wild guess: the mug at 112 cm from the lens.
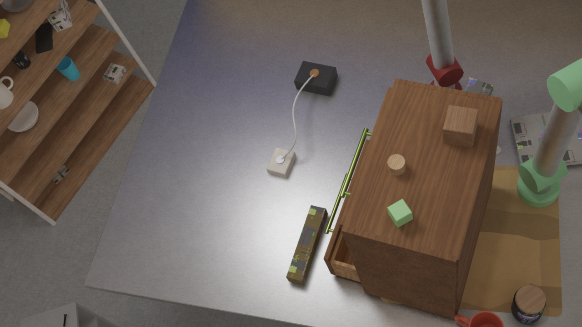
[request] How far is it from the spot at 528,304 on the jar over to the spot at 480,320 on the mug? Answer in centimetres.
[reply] 13
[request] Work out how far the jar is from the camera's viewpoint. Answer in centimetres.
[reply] 145
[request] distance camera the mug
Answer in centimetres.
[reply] 153
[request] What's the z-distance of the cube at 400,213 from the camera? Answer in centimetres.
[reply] 124
